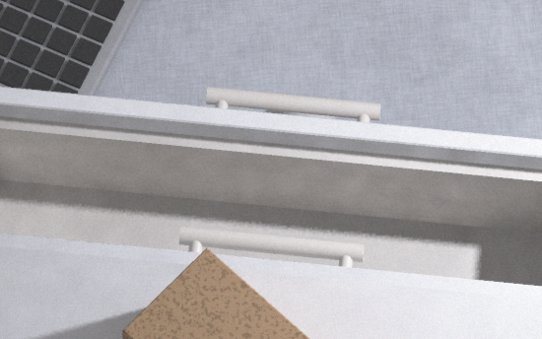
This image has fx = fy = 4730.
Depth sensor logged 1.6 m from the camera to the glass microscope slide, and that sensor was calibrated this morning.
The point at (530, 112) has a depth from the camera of 3.32 m.
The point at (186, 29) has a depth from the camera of 3.34 m.
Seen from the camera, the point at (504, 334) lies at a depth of 2.74 m.
